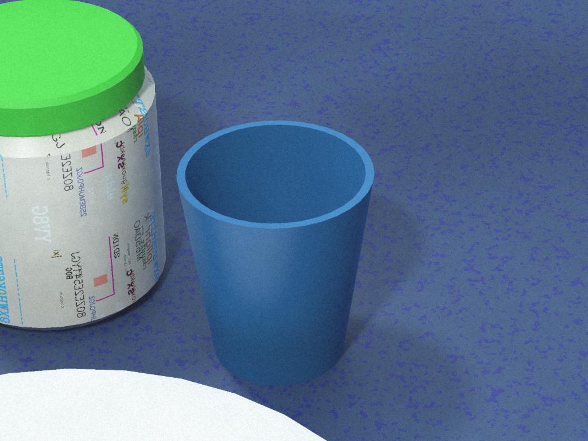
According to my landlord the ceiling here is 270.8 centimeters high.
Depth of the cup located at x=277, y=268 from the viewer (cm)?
61.9

